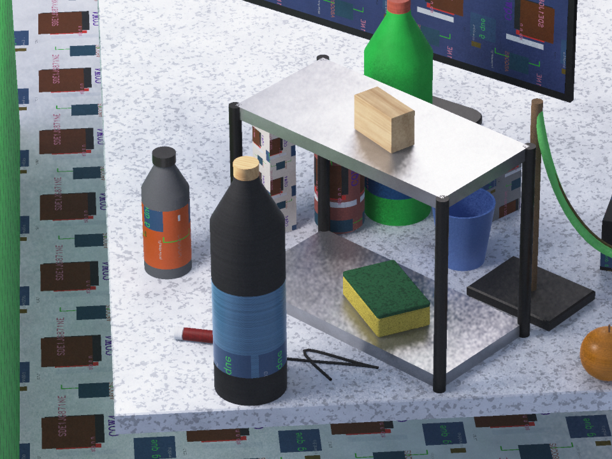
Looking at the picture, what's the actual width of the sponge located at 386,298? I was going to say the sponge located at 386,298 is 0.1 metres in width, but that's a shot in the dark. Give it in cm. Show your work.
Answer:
Distance from the camera: about 397.3 cm
Opposite edges: (362, 317), (410, 278)
Size in the image = sqrt((410 - 362)^2 + (317 - 278)^2) = 62 px
Focal length: about 3240 px
Physical size = distance from the camera * size in the image / focal length = 397.3 * 62 / 3240 = 7.6 cm
